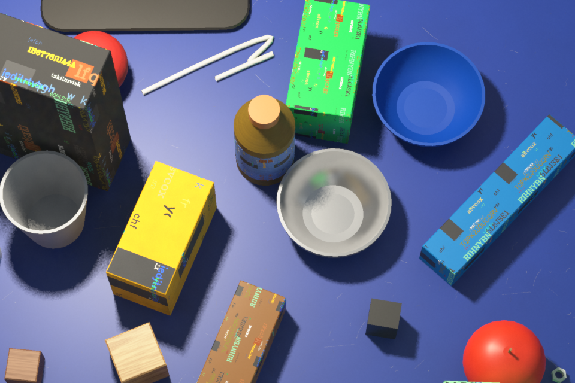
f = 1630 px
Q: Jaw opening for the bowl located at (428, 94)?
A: 11 centimetres
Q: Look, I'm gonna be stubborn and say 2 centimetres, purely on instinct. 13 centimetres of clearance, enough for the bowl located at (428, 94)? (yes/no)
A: yes
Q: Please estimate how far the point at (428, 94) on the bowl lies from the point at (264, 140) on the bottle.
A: 22 centimetres
